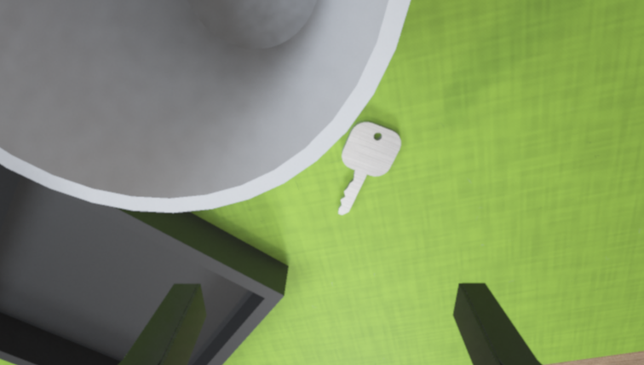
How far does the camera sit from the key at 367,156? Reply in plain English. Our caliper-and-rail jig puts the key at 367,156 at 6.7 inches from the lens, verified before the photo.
According to the information above, 6.7 inches.
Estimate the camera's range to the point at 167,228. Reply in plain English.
6.8 inches.
